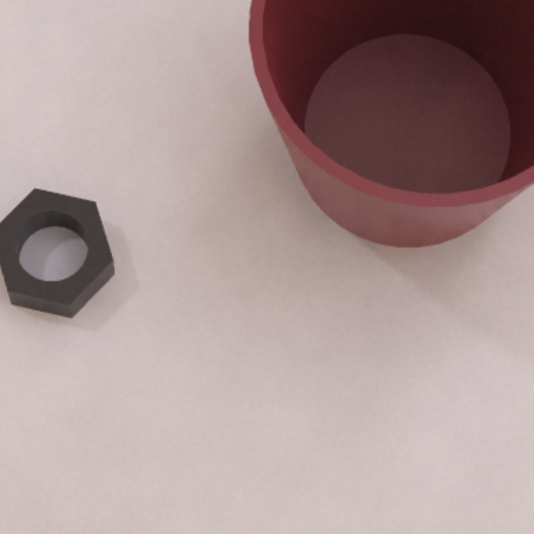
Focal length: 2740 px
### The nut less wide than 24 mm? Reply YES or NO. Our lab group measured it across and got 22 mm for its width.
YES.

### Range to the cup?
584 mm.

